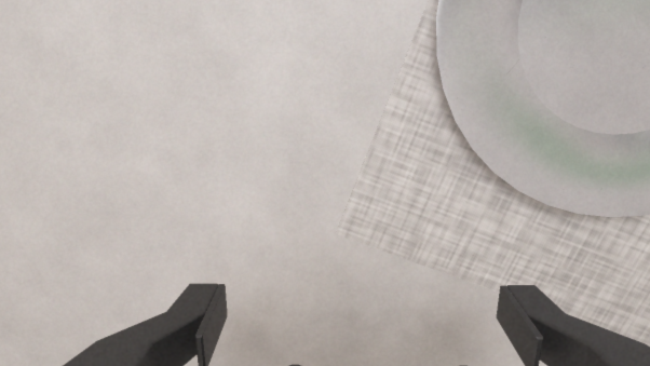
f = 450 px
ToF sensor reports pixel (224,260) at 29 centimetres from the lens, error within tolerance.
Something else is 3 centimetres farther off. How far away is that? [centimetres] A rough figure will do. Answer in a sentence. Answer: Going by the figure you gave, it's 32 centimetres.
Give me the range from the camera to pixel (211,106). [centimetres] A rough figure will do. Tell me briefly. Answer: Depth: 26 centimetres.
